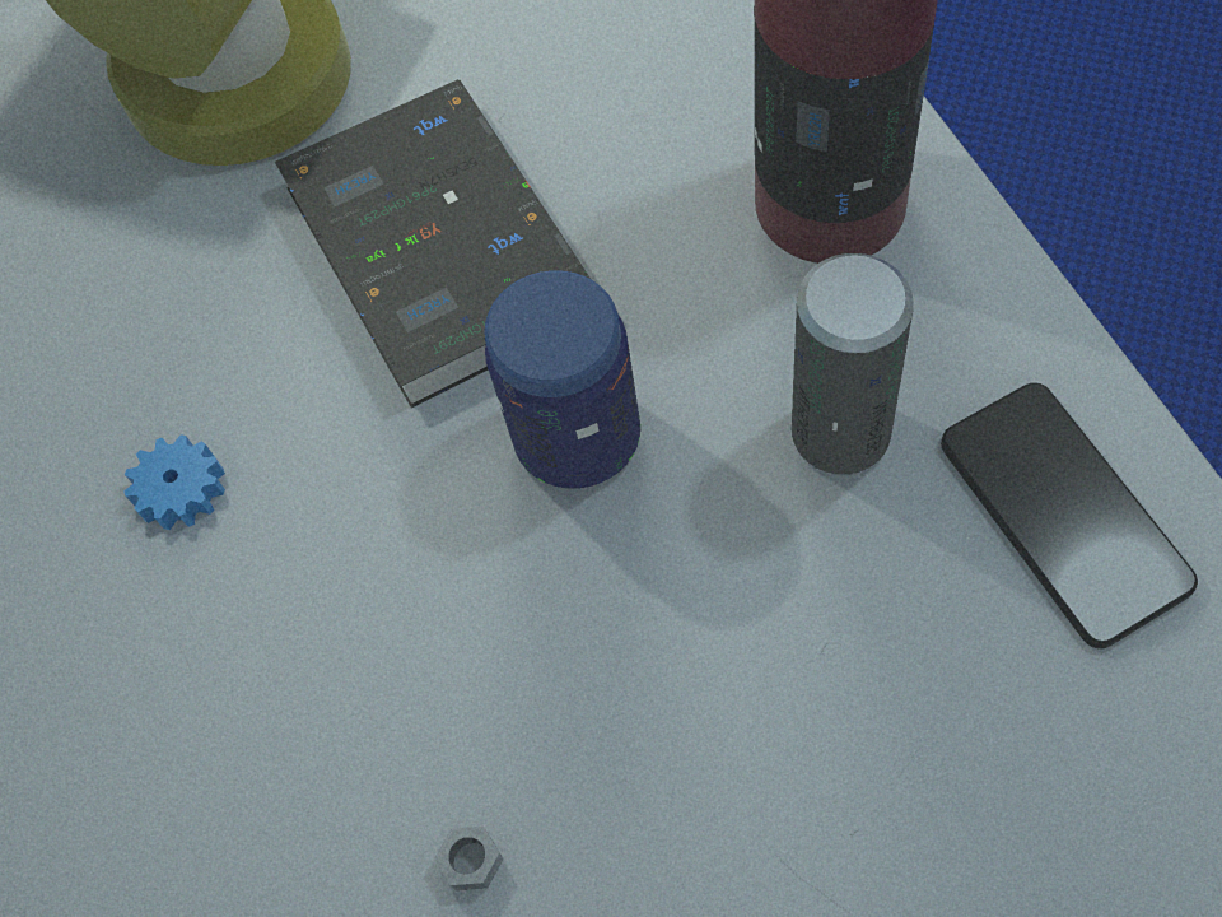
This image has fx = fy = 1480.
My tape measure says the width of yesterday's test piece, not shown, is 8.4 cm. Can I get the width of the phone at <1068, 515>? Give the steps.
Depth ≈ 75.7 cm
Edges: (1017, 550), (1118, 475)
Size in the image = √((1118 − 1017)² + (550 − 475)²) = 126 px
True size = depth × size in the image ÷ focal length = 75.7 × 126 ÷ 1480 = 6.4 cm
